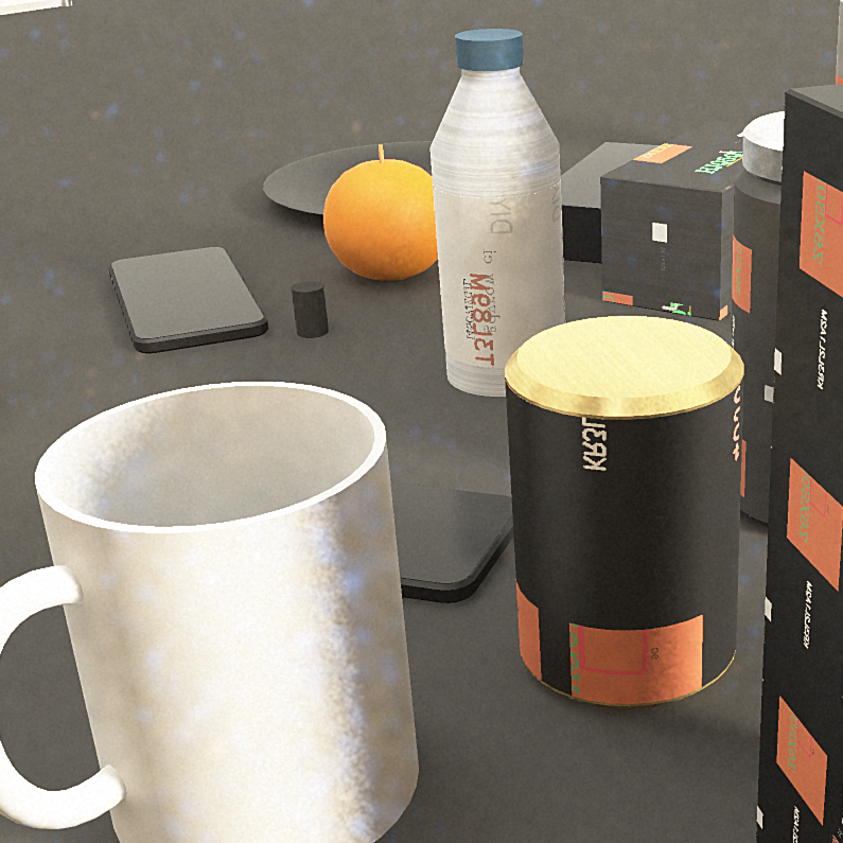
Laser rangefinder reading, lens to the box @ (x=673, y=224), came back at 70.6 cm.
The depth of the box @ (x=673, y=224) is 70.6 cm.
